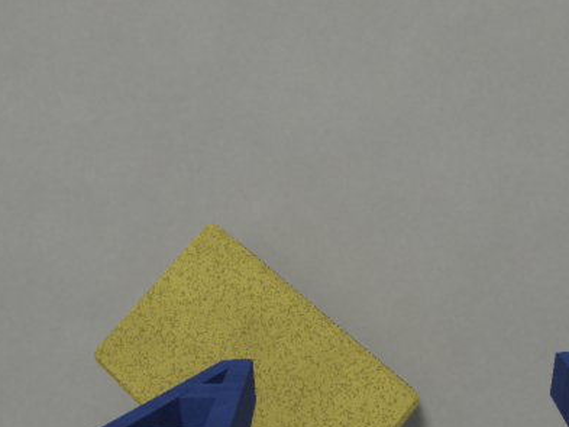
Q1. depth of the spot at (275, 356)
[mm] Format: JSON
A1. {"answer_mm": 187}

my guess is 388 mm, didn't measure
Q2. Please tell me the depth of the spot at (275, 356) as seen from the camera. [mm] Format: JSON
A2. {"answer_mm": 187}

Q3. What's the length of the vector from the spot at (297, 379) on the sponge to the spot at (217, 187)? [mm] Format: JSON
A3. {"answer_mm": 105}

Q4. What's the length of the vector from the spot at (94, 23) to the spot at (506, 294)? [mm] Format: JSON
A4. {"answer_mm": 251}

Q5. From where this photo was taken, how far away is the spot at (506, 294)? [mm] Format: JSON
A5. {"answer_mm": 205}

